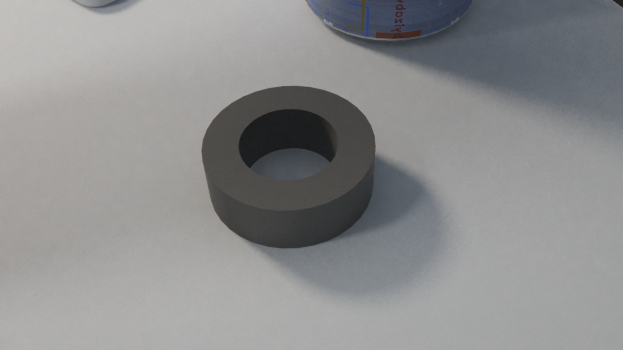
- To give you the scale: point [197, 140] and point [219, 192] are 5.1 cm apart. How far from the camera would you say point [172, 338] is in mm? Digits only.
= 226
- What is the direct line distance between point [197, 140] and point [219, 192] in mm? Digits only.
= 51
